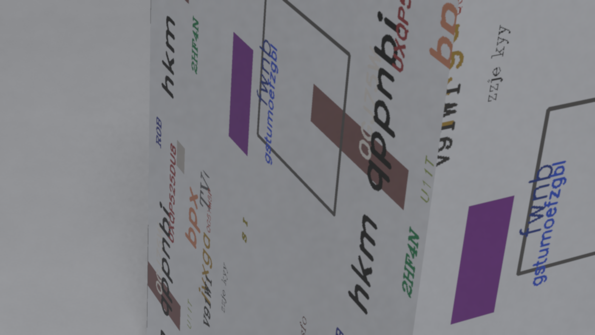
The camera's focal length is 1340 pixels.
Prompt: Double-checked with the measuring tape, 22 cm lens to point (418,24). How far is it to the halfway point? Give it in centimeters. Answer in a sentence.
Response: Going by the figure you gave, it's 11 centimeters.

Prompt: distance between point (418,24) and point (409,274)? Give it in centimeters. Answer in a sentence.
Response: It comes to 4.6 centimeters.

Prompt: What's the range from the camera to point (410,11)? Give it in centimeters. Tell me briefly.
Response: 22.1 centimeters from the camera.

